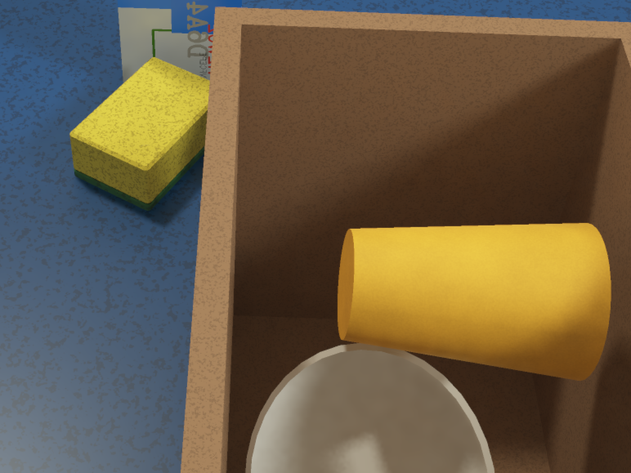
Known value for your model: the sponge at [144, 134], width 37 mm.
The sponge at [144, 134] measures 37 mm across.
